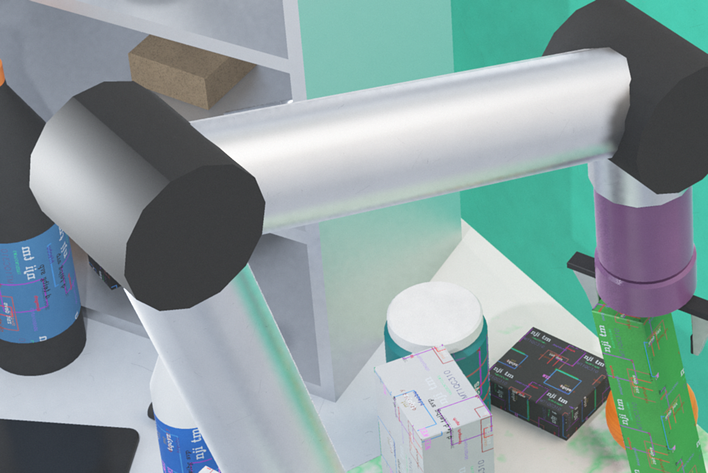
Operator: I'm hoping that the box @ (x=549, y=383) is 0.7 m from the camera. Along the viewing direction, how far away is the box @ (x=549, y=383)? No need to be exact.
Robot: I'd say 2.2 m.
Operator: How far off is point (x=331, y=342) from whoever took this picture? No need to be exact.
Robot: Estimated at 2.2 m.
